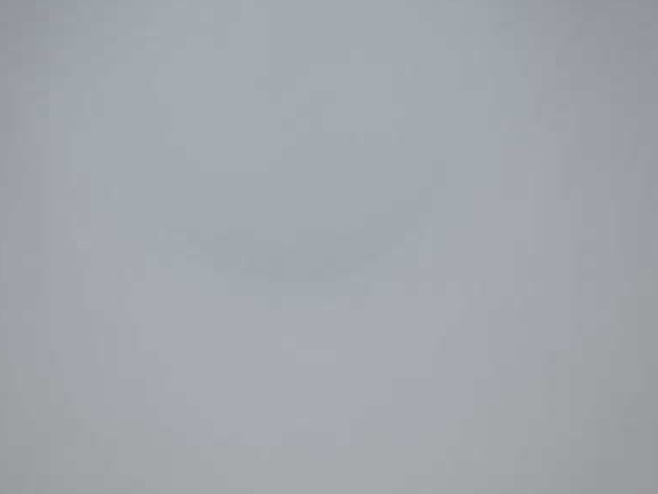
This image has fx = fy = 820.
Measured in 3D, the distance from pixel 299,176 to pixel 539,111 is 4.3 cm.
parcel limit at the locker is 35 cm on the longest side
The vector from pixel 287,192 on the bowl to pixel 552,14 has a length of 5.4 cm.
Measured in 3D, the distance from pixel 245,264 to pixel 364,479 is 4.5 cm.
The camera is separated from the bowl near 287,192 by 14.9 cm.
